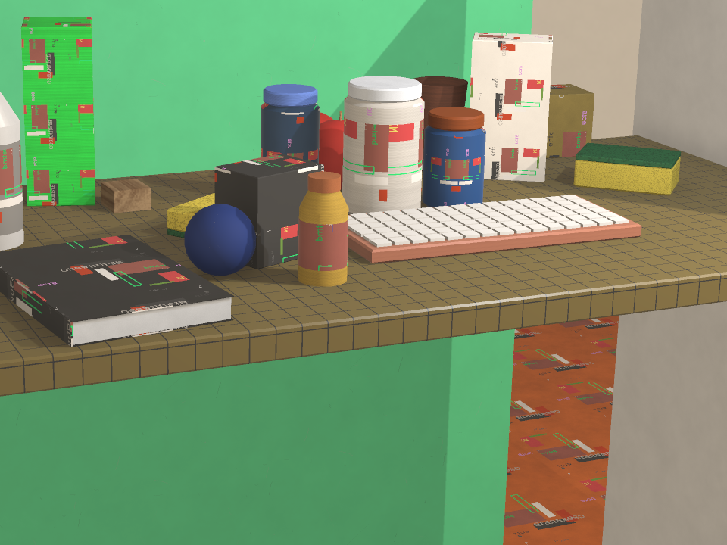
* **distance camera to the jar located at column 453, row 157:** 1.74 m.
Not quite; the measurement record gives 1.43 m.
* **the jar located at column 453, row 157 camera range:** 1.43 m.
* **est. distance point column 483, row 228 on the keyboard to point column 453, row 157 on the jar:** 0.1 m.
